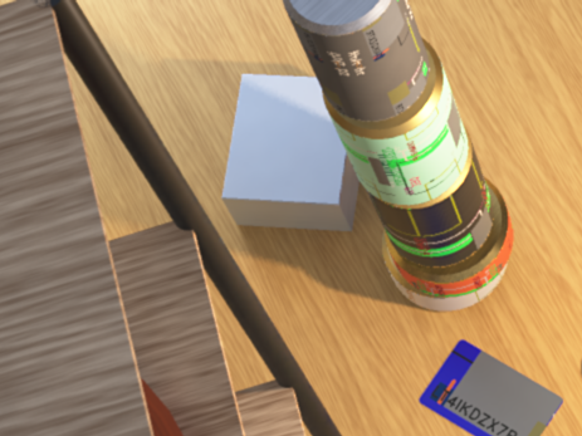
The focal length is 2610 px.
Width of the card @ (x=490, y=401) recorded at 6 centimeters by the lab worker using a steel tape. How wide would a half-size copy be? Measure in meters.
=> 0.03
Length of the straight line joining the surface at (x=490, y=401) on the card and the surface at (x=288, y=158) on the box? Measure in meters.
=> 0.25
